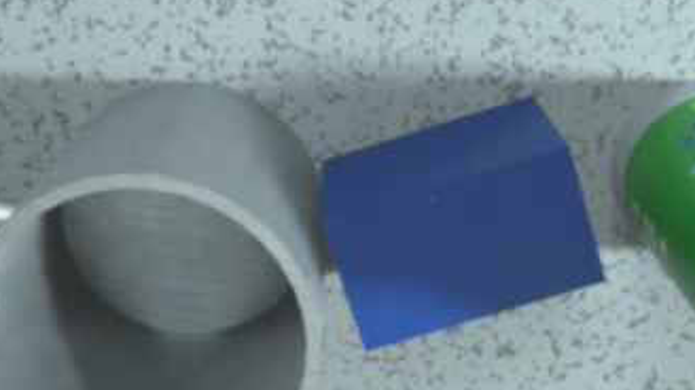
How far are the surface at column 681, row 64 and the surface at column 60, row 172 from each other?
Straight line: 17 centimeters.
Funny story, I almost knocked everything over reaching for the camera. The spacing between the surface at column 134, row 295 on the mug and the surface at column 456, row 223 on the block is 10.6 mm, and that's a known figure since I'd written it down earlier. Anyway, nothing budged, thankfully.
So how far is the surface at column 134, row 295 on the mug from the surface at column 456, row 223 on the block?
It looks closer to 10.6 centimeters, so I'd double-check that 10.6 mm.
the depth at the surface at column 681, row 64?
The camera is 31 centimeters from the surface at column 681, row 64.
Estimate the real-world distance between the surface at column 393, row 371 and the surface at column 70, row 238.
The distance is about 10.2 centimeters.
